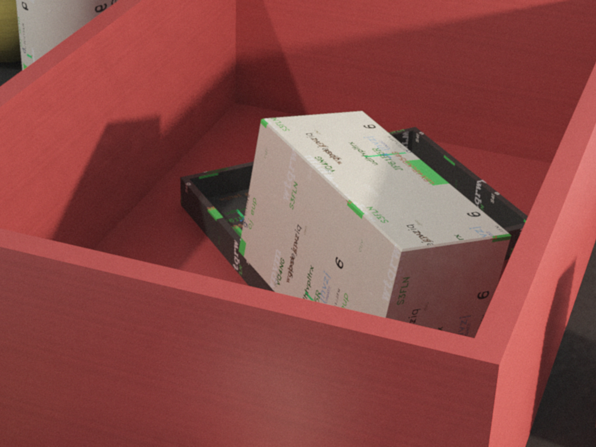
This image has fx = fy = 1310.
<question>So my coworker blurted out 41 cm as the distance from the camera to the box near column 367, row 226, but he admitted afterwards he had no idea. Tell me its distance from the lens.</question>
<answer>Around 55.7 cm.</answer>
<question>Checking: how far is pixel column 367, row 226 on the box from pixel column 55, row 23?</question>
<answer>Around 27.1 cm, point to point.</answer>
